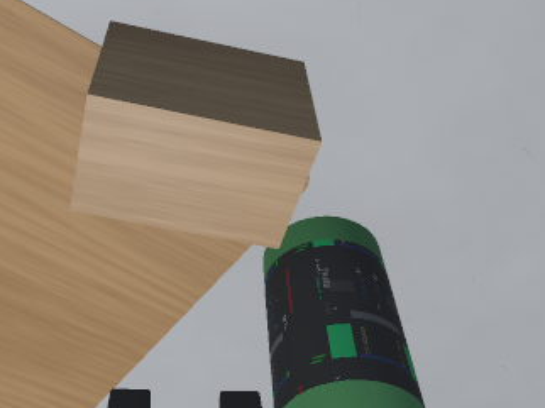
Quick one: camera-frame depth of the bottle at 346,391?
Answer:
23.4cm
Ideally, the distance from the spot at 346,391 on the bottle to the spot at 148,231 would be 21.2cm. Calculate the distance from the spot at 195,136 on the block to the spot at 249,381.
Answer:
20.3cm
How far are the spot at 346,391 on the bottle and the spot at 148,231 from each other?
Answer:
11.5cm
